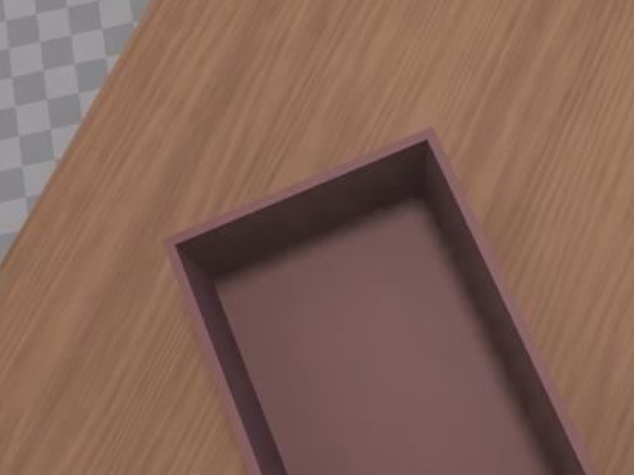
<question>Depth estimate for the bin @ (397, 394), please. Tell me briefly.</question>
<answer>Looks like 317 millimeters.</answer>
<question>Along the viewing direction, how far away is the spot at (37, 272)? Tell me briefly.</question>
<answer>Looks like 347 millimeters.</answer>
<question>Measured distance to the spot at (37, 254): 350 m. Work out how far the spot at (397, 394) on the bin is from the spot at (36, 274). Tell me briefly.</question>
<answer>~147 millimeters</answer>
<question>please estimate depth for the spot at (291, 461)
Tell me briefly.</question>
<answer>Somewhere near 316 millimeters.</answer>
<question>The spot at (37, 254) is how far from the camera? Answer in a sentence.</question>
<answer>It looks closer to 349 millimeters, so I'd double-check that 350 m.</answer>
